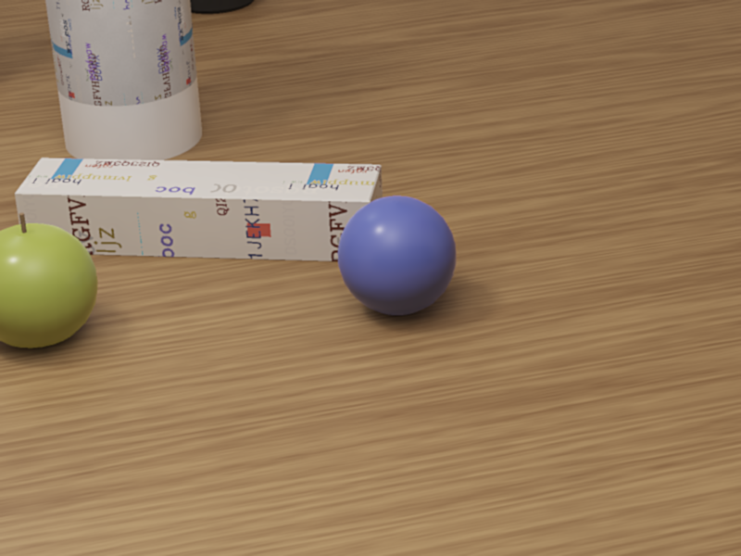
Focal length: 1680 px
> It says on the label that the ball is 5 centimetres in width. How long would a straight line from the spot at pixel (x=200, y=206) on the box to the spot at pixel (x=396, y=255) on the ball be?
11.9 centimetres
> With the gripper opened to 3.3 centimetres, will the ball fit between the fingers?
Nope
